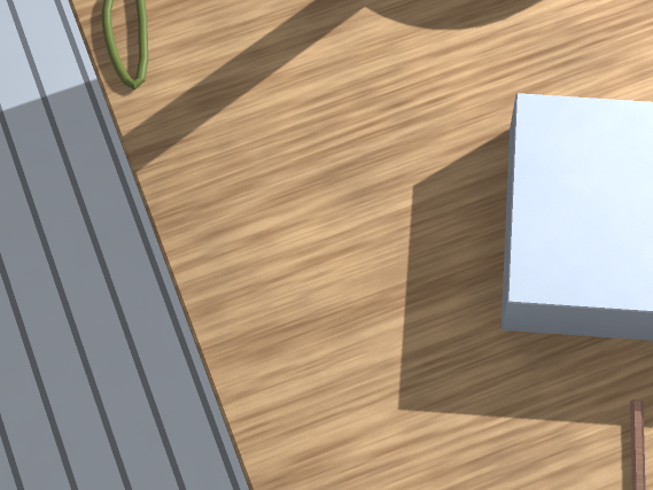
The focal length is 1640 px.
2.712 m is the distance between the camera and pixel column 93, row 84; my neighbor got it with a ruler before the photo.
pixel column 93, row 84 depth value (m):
2.712
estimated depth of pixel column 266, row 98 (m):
1.497
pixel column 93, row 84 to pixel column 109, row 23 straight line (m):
1.207
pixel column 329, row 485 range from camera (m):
1.358
